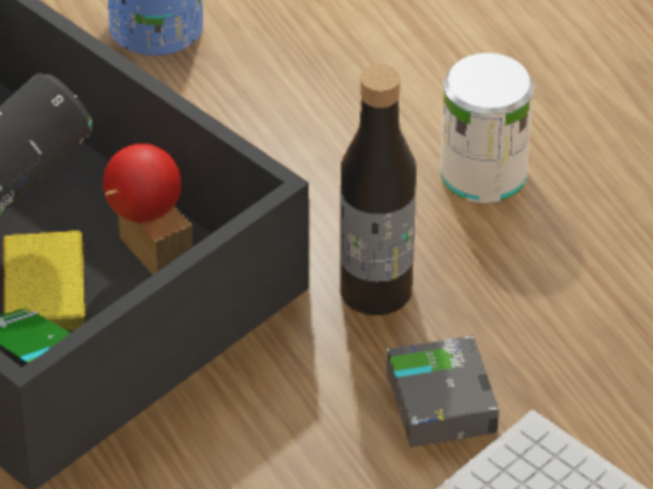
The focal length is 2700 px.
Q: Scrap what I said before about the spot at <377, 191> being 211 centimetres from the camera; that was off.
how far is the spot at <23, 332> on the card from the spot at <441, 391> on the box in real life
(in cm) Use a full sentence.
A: The vector from the spot at <441, 391> on the box to the spot at <23, 332> on the card has a length of 33 centimetres.
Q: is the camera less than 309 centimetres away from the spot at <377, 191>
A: yes
